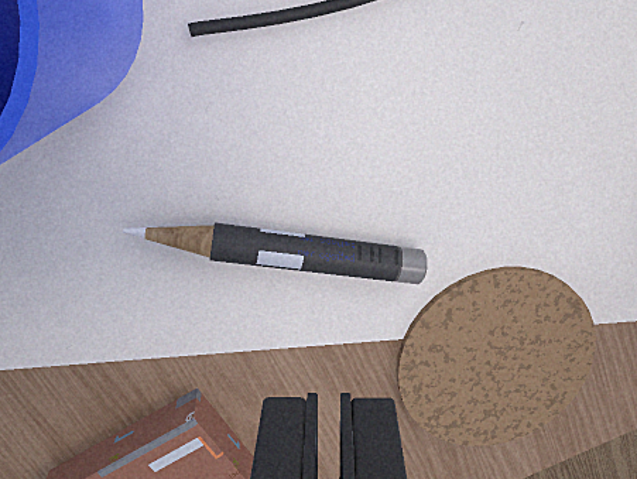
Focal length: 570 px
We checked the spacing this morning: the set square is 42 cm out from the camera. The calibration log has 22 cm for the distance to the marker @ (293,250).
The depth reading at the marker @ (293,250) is 22 cm.
